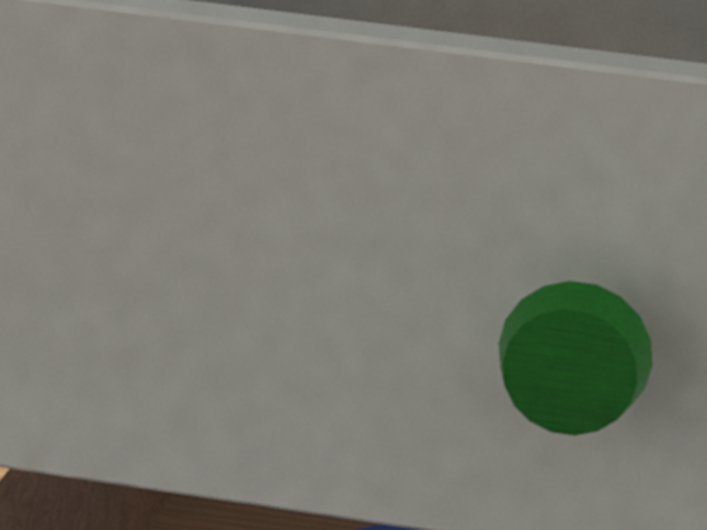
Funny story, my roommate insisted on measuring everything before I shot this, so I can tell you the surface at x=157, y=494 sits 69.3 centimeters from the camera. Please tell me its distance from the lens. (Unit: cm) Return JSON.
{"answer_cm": 69.3}
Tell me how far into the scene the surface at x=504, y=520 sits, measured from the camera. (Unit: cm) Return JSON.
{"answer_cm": 44.8}
